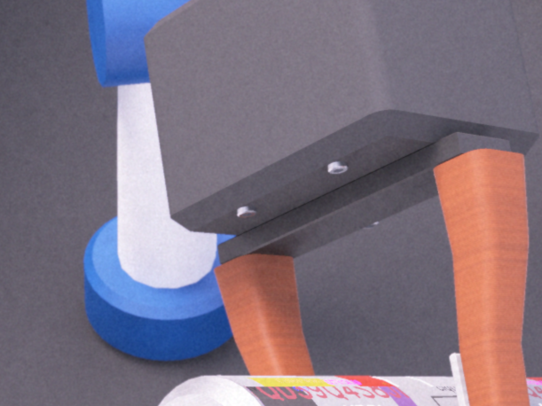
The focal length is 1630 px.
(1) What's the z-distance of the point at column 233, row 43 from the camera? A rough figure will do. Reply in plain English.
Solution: The z-distance from the camera to the point at column 233, row 43 is 41 cm.
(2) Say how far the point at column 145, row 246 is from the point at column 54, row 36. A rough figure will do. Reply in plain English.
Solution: Straight-line distance, the point at column 145, row 246 to the point at column 54, row 36: 25 cm.
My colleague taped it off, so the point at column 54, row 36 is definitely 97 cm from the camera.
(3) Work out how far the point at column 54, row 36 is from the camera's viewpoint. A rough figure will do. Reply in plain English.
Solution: The camera is separated from the point at column 54, row 36 by 97 cm.
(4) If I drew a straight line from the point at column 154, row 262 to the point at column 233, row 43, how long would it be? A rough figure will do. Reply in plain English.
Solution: From the point at column 154, row 262 to the point at column 233, row 43 it is 34 cm.
